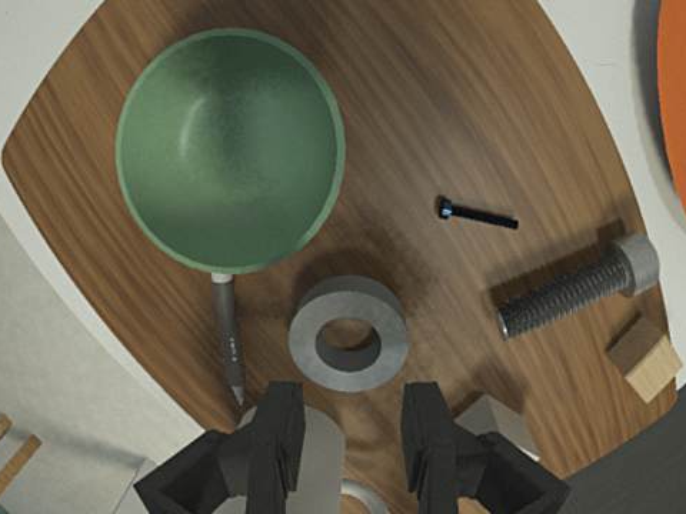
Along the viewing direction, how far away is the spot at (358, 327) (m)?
0.193
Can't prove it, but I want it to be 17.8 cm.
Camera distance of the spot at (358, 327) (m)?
0.193
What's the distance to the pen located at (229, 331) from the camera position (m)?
0.188
